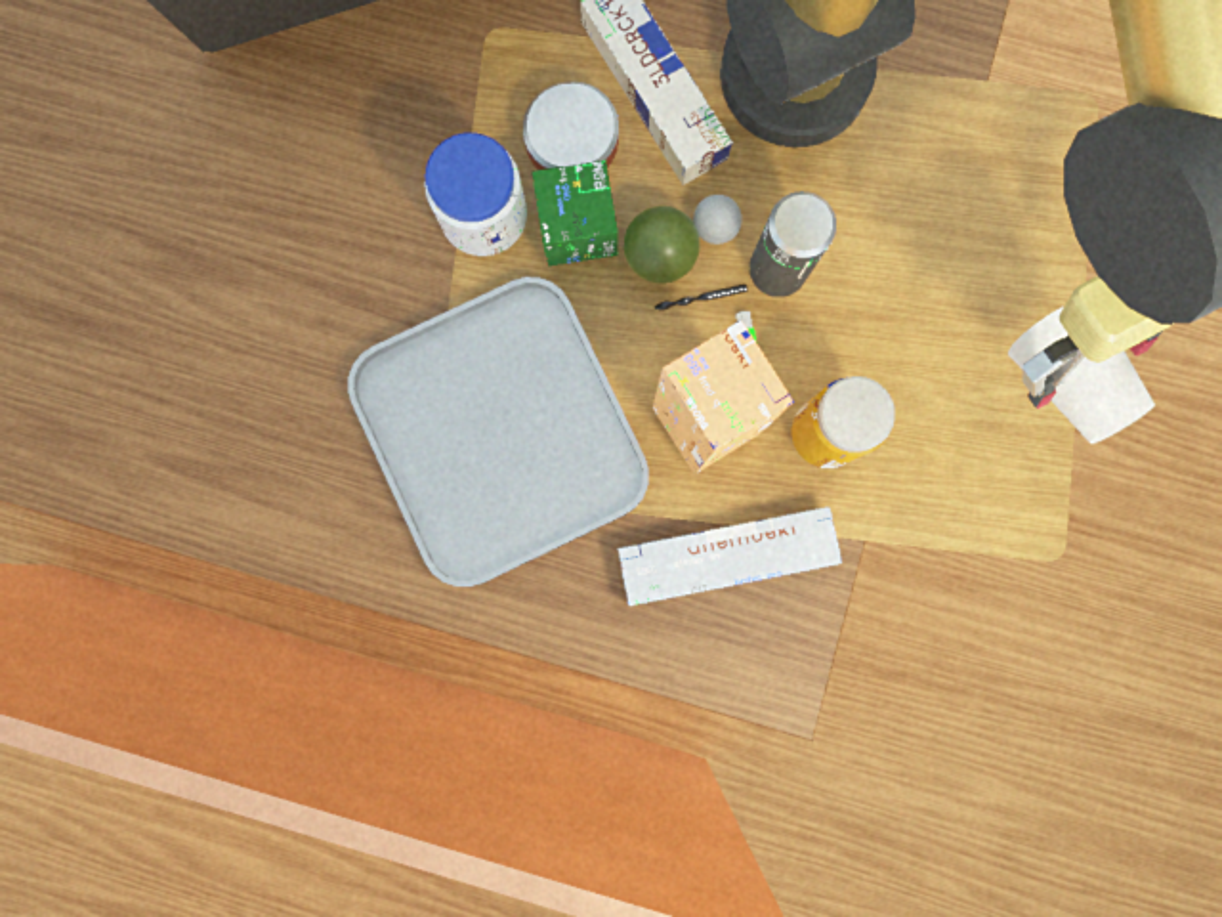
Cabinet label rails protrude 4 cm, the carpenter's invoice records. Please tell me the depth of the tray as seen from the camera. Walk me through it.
Real size ≈ 21.1 cm
Opposite edges: (389, 482), (605, 381)
Size in pixels = √((605 - 389)² + (482 - 381)²) = 238 px
Focal length ≈ 1090 px
Distance = focal length × real size / size in pixels = 1090 × 21.1 / 238 = 96.6 cm
